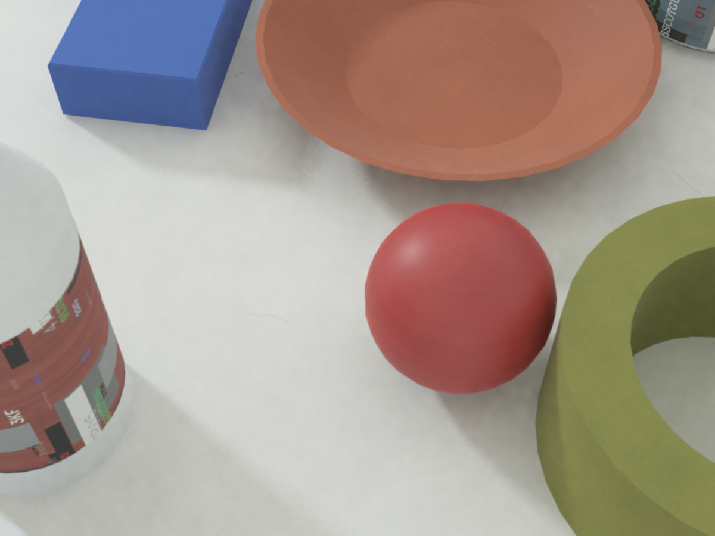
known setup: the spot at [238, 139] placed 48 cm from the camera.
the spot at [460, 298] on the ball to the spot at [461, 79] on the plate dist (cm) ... 19
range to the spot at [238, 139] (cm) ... 48
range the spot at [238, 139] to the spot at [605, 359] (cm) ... 22
